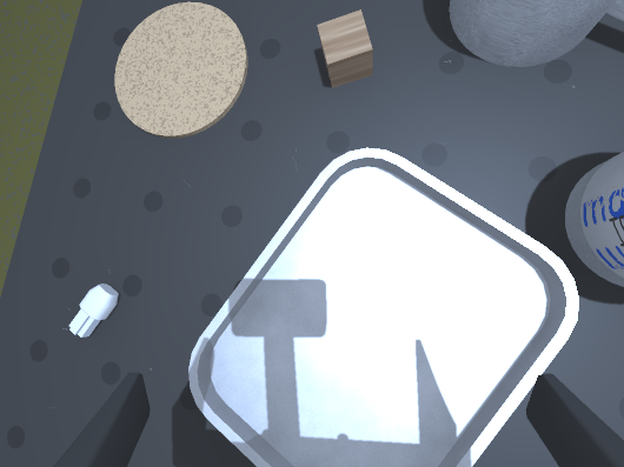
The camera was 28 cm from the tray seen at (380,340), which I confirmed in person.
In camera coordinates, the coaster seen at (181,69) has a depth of 33.6 cm.
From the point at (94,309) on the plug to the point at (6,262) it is 157.3 cm.
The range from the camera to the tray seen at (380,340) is 28 cm.
